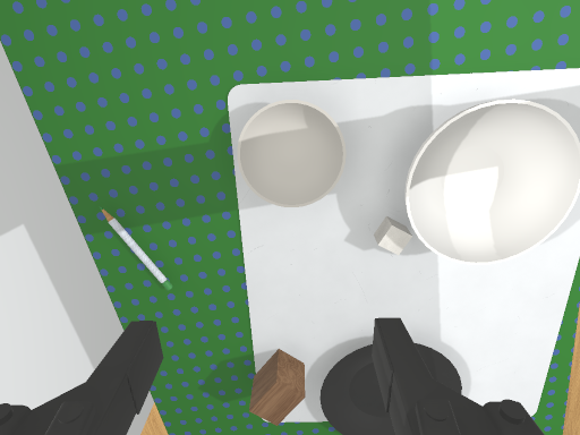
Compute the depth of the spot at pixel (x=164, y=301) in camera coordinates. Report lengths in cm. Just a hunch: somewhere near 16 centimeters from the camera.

The spot at pixel (x=164, y=301) sits 47.1 centimeters from the camera.

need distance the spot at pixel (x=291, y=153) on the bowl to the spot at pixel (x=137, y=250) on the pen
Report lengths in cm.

Measured in 3D, the distance from the spot at pixel (x=291, y=153) on the bowl to the spot at pixel (x=137, y=250) on the pen is 21.5 centimeters.

